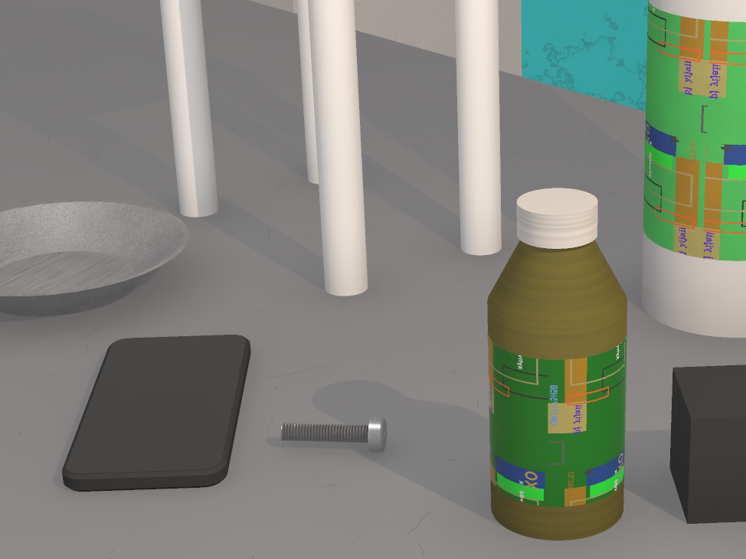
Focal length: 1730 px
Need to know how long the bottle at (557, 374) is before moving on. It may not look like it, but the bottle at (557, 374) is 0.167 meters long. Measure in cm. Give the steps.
Actual span = 16.7 cm (as stated)
There's nothing to calculate: the length is 16.7 cm.
